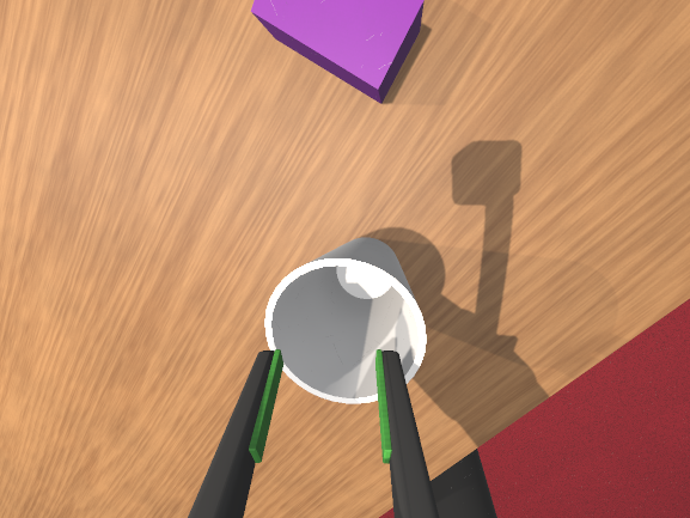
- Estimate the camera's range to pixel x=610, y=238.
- roughly 167 millimetres
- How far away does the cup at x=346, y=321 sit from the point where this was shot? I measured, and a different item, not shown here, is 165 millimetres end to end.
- roughly 175 millimetres
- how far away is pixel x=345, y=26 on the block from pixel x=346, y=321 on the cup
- roughly 154 millimetres
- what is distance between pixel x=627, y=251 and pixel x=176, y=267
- roughly 312 millimetres
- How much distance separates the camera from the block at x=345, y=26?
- roughly 139 millimetres
